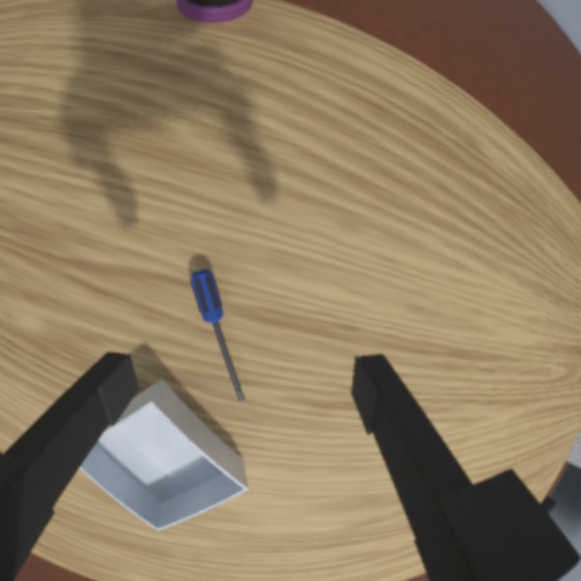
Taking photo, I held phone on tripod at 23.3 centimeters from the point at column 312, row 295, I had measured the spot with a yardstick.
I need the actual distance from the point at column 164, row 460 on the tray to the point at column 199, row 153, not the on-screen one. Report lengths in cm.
Approximately 26.8 centimeters
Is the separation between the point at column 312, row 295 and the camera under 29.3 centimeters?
Yes
